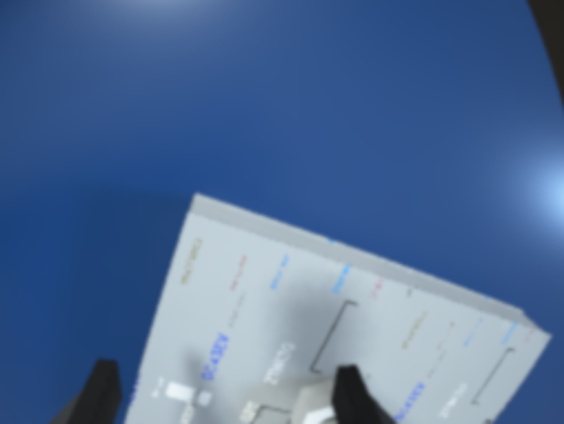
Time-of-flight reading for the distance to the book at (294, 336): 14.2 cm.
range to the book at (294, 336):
14.2 cm
